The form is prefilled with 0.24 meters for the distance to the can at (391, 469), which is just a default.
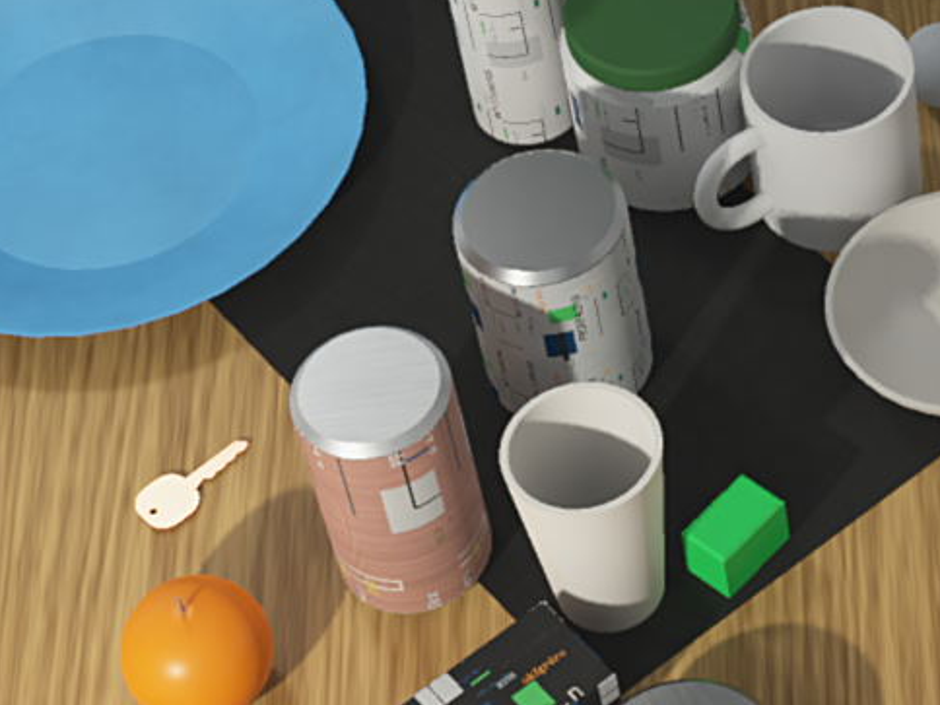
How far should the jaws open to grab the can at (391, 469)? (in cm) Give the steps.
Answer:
Distance ≈ 145.9 cm
Edge pixels: (317, 493), (469, 446)
Size in pixels = √((469 - 317)² + (493 - 446)²) = 159 px
Focal length ≈ 3580 px
True size = distance × size in pixels / focal length = 145.9 × 159 / 3580 = 6.5 cm
